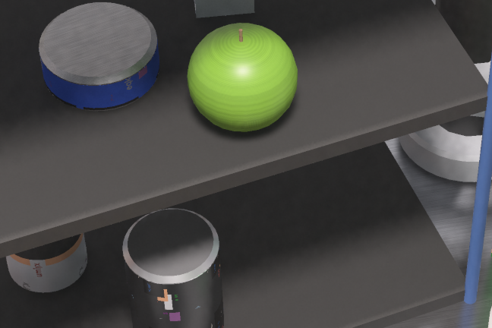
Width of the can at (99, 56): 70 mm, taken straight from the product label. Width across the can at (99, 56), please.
70 mm
